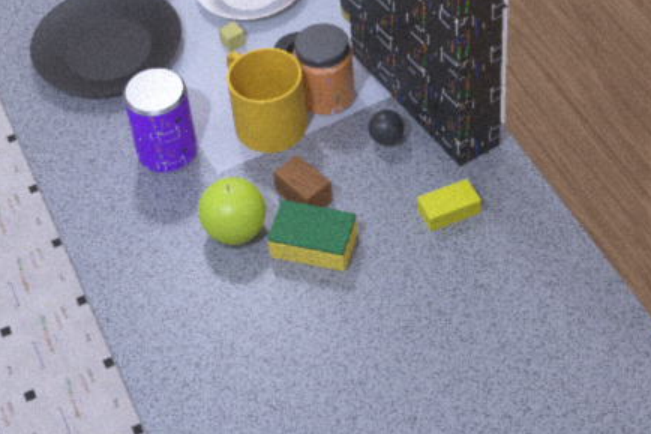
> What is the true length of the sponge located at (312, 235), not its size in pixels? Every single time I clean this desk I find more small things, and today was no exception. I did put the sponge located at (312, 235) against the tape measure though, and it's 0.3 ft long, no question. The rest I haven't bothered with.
It's 0.3 ft long.
